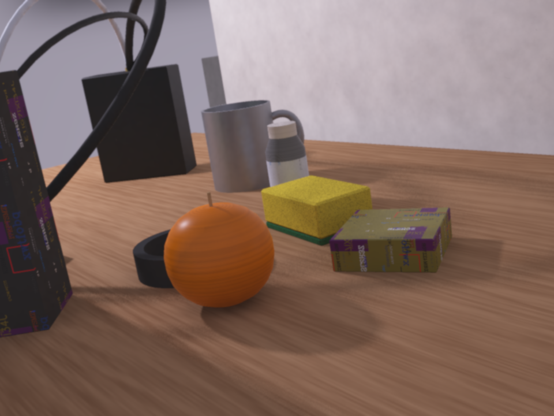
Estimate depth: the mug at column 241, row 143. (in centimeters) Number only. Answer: 78.7
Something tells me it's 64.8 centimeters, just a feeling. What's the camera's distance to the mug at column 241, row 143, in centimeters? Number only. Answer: 78.7
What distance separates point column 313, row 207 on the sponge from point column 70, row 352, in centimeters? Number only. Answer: 22.9
